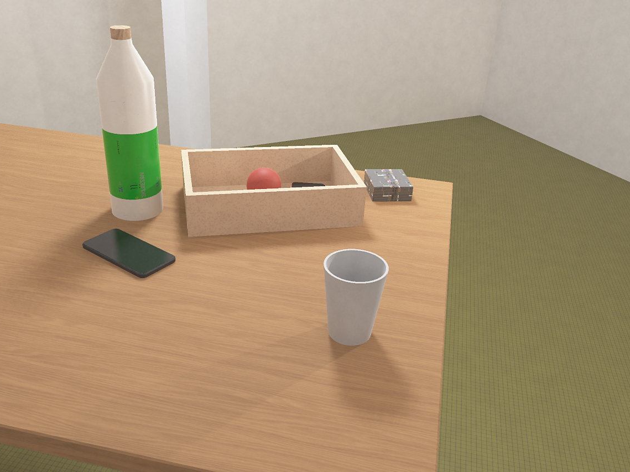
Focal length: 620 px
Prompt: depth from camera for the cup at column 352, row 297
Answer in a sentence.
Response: Measured from the camera, the cup at column 352, row 297 is 74.5 cm away.

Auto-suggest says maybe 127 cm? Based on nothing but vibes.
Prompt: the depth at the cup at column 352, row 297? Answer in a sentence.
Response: Seen from the camera, the cup at column 352, row 297 lies at a depth of 74.5 cm.

